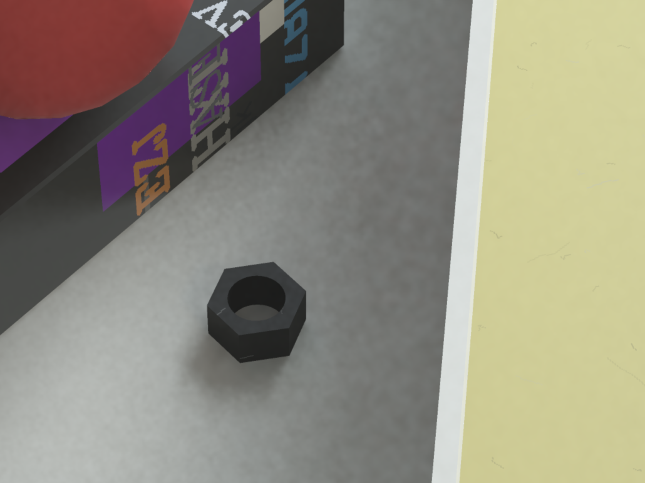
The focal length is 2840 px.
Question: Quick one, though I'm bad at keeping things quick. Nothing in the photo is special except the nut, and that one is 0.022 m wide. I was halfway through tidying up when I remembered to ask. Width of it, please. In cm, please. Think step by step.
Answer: True span ≈ 2.2 cm, as given
No estimate is needed, so the answer is 2.2 cm.
